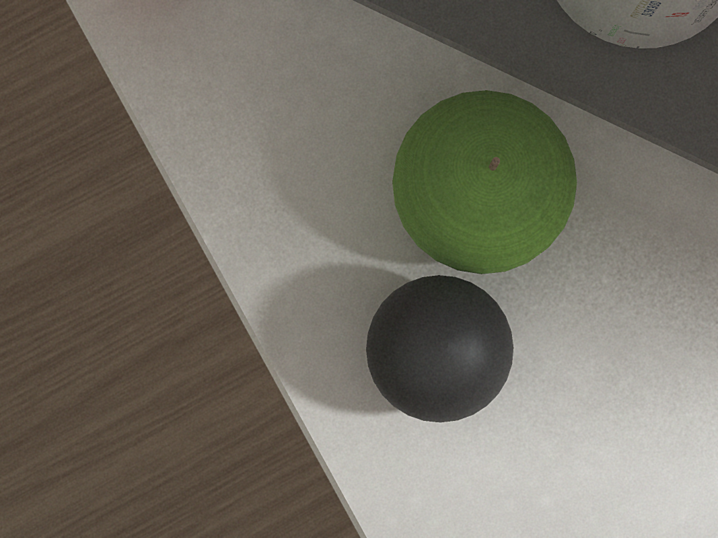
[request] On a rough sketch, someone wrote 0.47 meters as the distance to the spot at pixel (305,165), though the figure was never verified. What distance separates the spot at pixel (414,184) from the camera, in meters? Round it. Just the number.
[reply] 0.46
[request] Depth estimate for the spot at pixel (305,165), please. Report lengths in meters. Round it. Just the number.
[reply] 0.51
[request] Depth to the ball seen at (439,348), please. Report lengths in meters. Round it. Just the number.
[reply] 0.45
